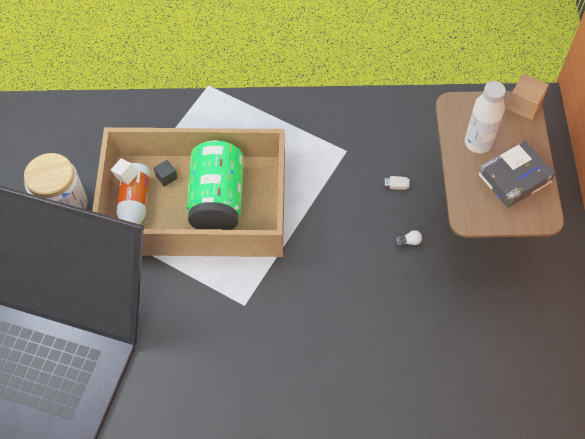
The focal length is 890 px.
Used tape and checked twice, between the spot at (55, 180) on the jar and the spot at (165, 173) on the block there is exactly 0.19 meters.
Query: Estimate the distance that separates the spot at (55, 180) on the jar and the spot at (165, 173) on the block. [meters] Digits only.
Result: 0.19
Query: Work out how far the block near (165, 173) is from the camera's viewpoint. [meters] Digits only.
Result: 1.53
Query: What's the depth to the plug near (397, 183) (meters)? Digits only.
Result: 1.54
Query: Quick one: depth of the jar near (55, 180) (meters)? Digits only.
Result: 1.44
